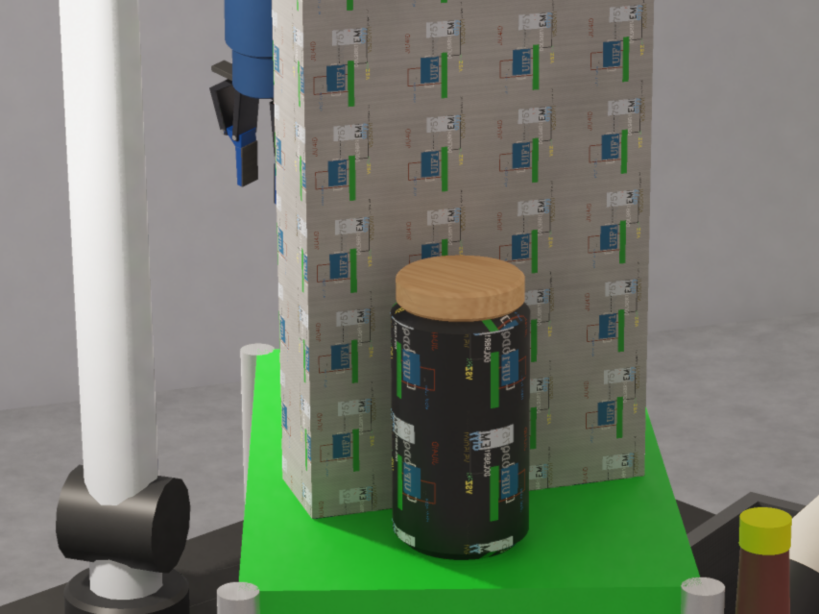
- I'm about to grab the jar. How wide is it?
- Approximately 0.07 m.
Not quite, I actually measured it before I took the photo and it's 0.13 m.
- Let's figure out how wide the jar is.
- From what you told me, 0.13 m.
